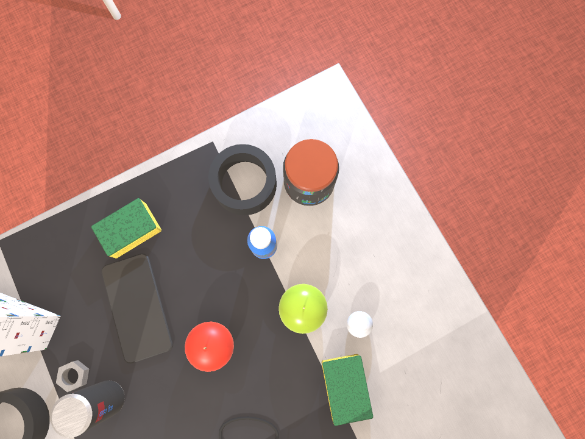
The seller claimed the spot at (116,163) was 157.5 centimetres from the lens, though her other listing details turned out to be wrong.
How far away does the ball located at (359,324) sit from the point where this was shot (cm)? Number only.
74.3
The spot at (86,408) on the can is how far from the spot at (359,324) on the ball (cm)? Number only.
38.6
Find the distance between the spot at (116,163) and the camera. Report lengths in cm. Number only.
164.9
